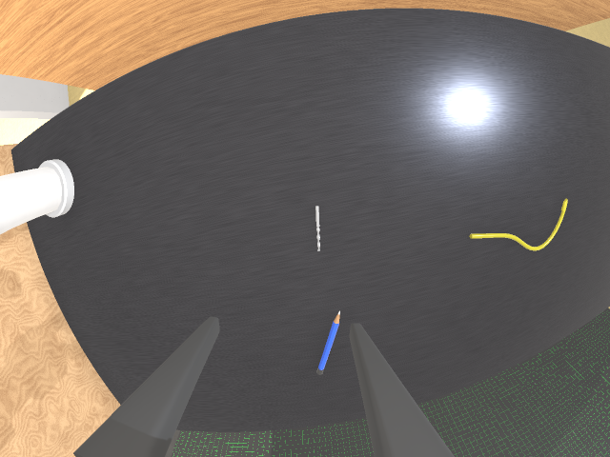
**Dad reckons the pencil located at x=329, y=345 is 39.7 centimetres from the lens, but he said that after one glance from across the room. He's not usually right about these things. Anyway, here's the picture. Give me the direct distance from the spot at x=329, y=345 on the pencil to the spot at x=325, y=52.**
A string stretched from the spot at x=329, y=345 on the pencil to the spot at x=325, y=52 would measure 38.9 centimetres.

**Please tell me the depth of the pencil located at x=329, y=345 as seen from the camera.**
The z-distance from the camera to the pencil located at x=329, y=345 is 38.1 centimetres.

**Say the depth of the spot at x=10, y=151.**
Relative to the camera, the spot at x=10, y=151 sits at a depth of 29.3 centimetres.

